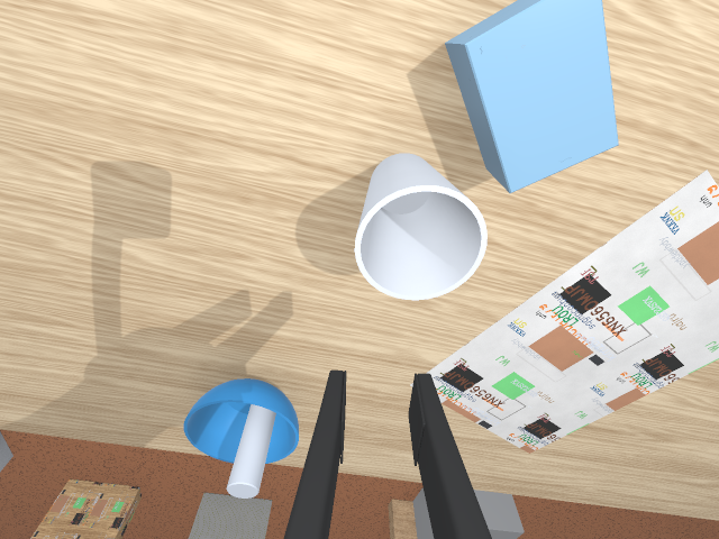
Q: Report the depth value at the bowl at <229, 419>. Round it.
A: 38 centimeters.
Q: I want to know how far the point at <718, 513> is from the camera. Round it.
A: 54 centimeters.
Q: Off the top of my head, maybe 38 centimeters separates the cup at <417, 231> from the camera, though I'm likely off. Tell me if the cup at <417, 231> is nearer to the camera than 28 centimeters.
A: Yes.
